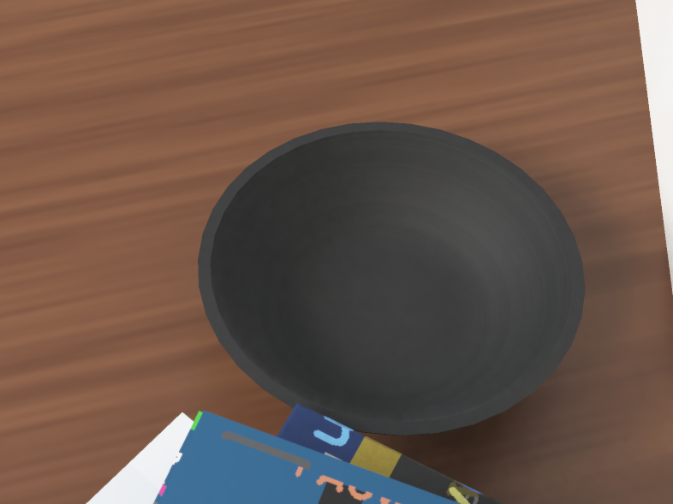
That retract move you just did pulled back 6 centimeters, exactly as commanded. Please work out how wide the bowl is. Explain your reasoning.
Depth ≈ 23.0 cm
Opposite edges: (211, 214), (572, 341)
Apparent size = √((572 − 211)² + (341 − 214)²) = 383 px
Focal length ≈ 990 px
Real size = depth × apparent size / focal length = 23.0 × 383 / 990 = 8.9 cm
